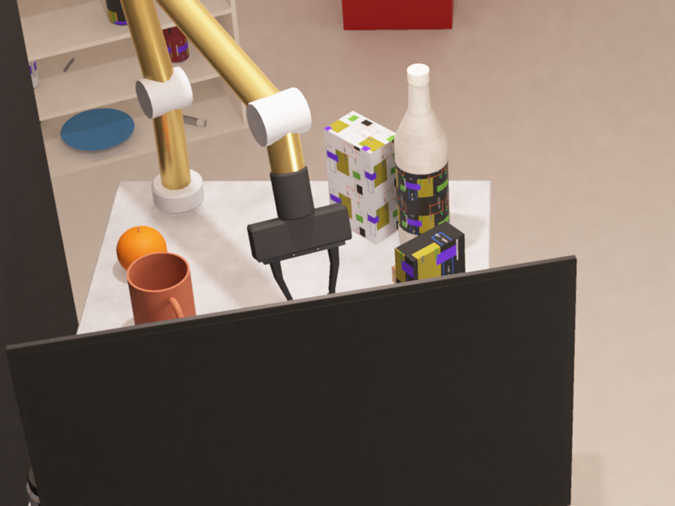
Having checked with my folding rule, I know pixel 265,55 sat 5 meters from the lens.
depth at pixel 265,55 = 5 meters
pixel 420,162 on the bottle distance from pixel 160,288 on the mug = 0.4 meters
